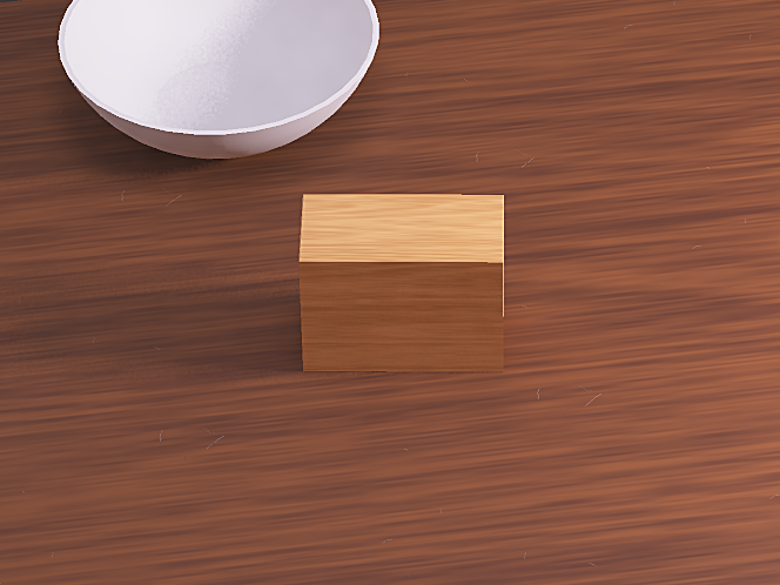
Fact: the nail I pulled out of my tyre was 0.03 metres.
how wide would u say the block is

0.09 metres

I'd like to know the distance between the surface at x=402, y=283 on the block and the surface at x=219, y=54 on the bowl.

0.26 metres

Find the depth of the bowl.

2.18 metres

